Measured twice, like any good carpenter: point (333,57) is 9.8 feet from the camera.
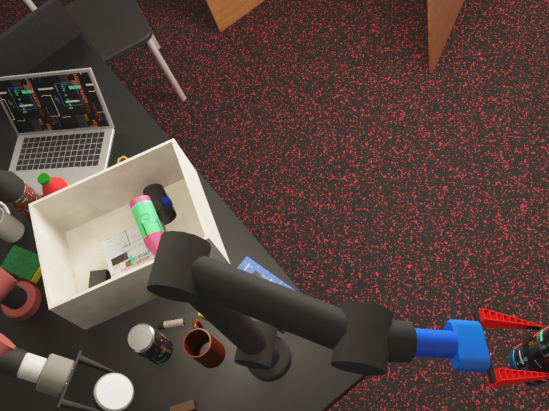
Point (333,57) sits 9.8 feet from the camera.
